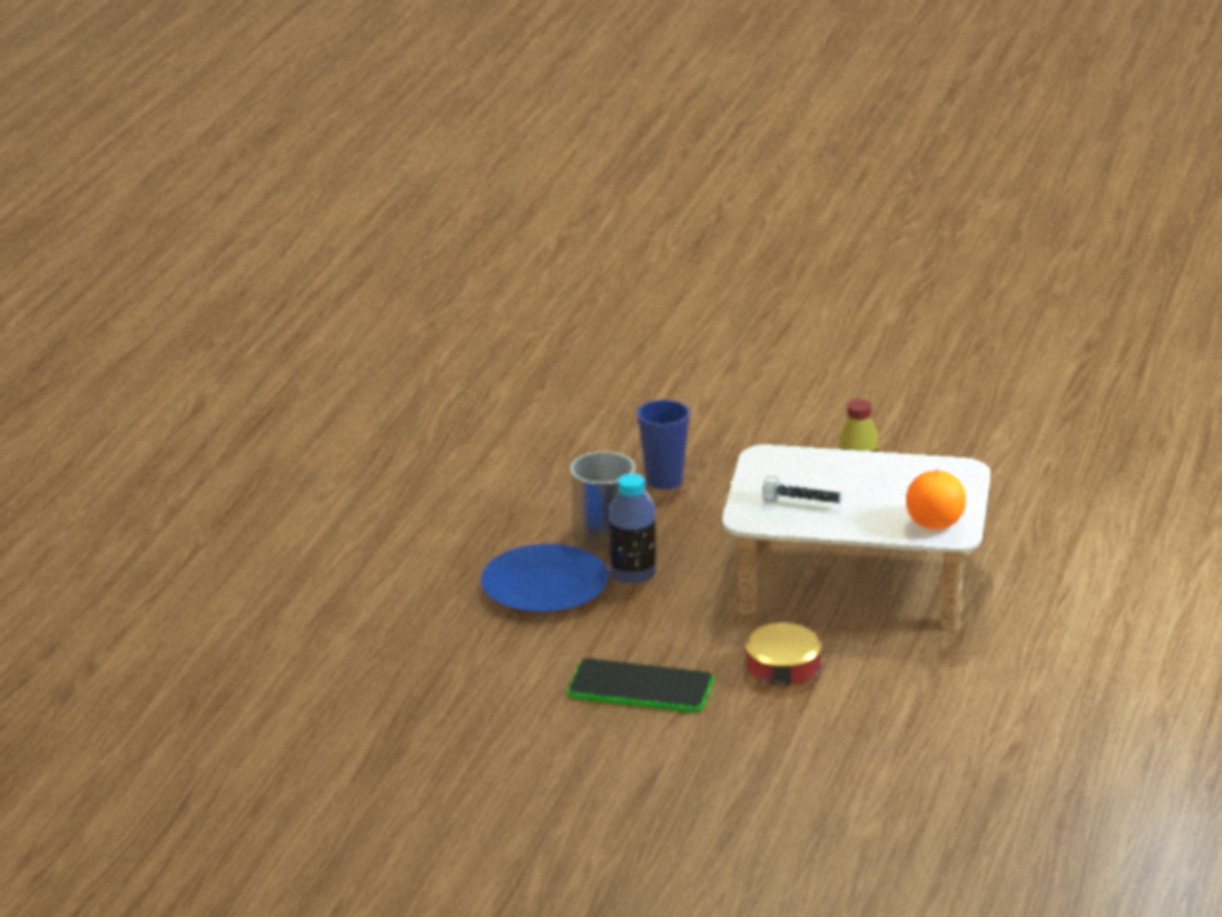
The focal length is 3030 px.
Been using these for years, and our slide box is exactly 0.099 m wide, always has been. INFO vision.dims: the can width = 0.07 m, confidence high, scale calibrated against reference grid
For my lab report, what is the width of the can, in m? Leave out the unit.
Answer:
0.07
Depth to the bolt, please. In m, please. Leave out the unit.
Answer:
2.95
